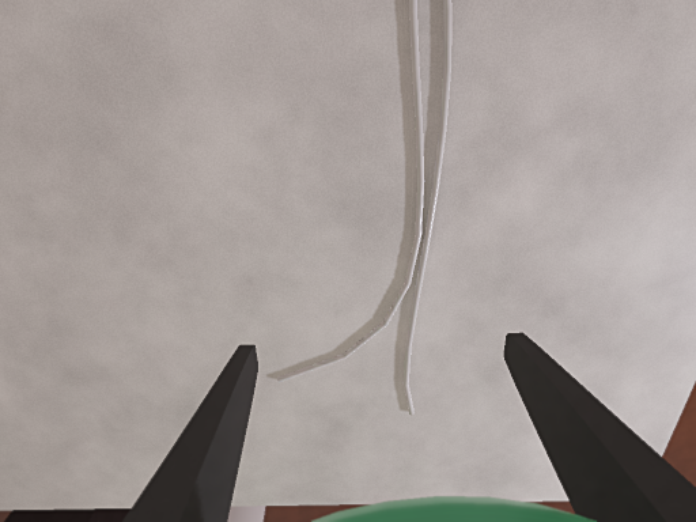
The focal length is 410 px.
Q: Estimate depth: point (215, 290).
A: 0.221 metres.
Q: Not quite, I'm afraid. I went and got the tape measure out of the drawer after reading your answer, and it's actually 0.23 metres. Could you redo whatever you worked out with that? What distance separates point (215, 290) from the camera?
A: 0.23 metres.
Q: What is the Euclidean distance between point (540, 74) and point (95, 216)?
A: 0.228 metres.
